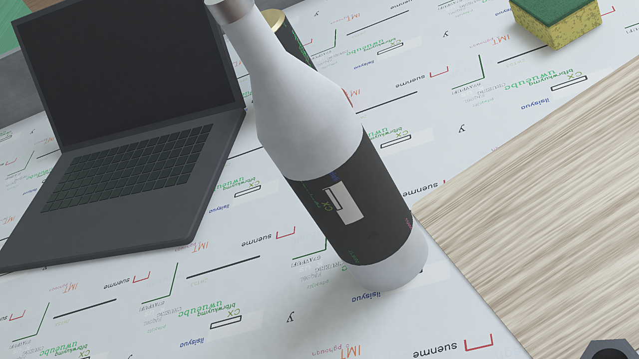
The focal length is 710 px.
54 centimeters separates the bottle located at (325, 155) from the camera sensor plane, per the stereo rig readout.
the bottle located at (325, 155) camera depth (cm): 54
